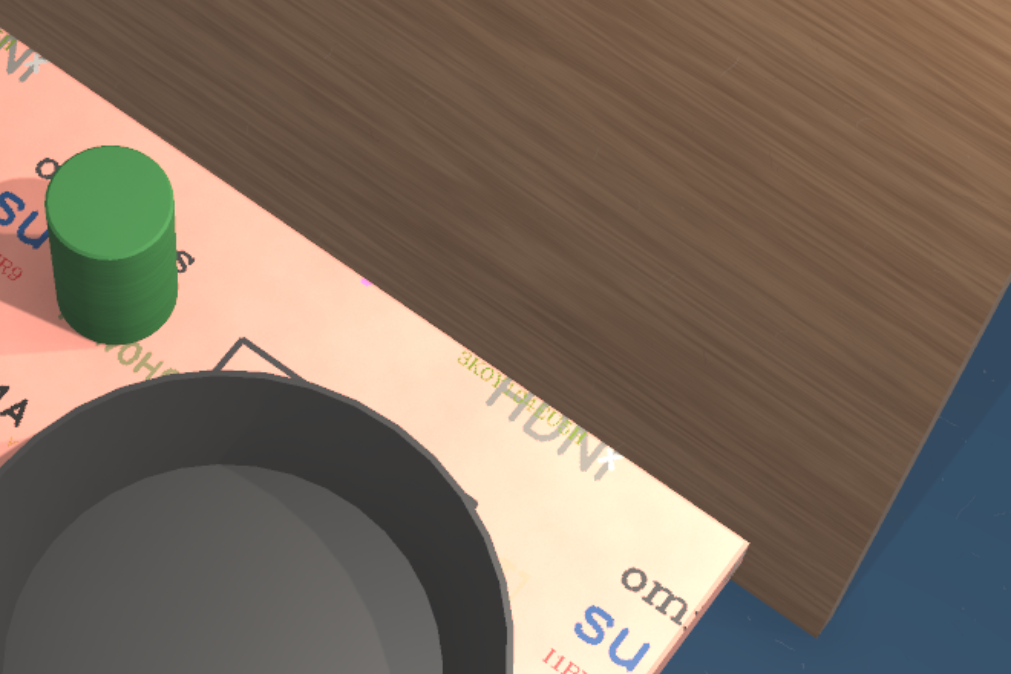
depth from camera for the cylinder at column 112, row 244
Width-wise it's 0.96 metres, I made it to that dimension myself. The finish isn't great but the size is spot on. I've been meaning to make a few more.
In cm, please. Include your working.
0.96 metres can't be right, so I'll go by the picture.
Physical span ≈ 5.3 cm
Opposite edges: (51, 248), (175, 241)
Apparent span = √((175 − 51)² + (248 − 241)²) = 124 px
Focal length ≈ 2940 px
Depth = focal length × physical span / apparent span = 2940 × 5.3 / 124 = 125.7 cm
